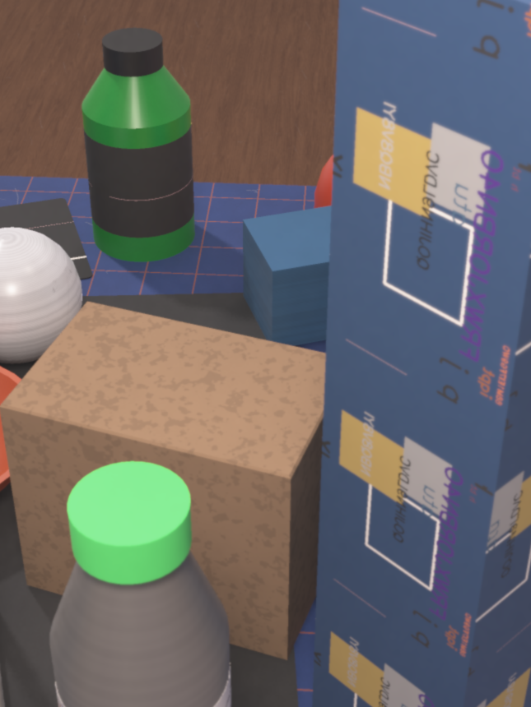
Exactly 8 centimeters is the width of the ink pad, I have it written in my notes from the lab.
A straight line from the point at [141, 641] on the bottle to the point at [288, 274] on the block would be 30.4 centimeters long.
